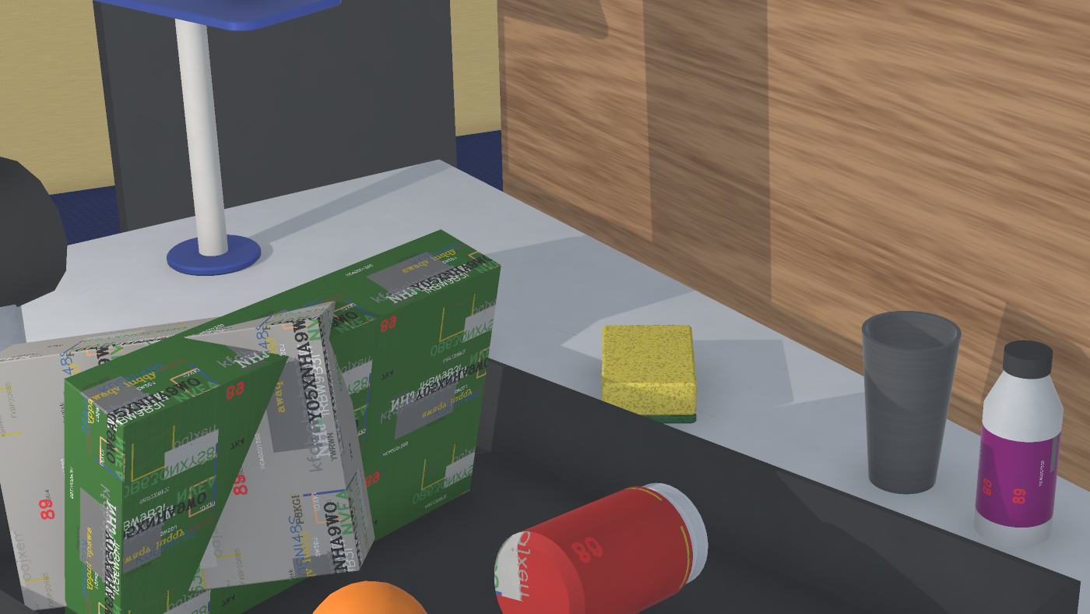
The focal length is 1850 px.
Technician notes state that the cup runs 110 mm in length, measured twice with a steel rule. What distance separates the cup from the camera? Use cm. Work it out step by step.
Physical span ≈ 11.0 cm, as given
Edge pixels: (911, 311), (911, 493)
Apparent span = 493 - 311 = 182 px
Distance from the camera = focal length · physical span / apparent span = 1850 · 11.0 / 182 = 111.8 cm
